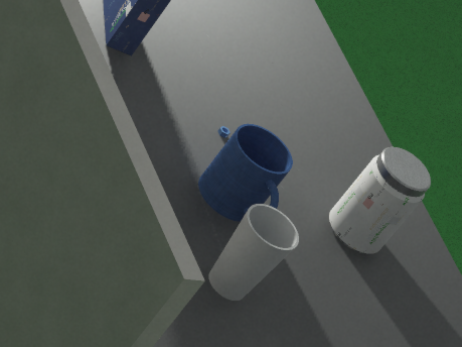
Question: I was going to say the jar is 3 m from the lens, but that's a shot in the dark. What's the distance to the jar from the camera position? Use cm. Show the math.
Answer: Actual size ≈ 13.8 cm
Endpoints: (344, 243), (415, 157)
Apparent size = sqrt((415 - 344)^2 + (243 - 157)^2) = 112 px
Focal length ≈ 2450 px
Distance from the camera = focal length * actual size / apparent size = 2450 * 13.8 / 112 = 301.9 cm
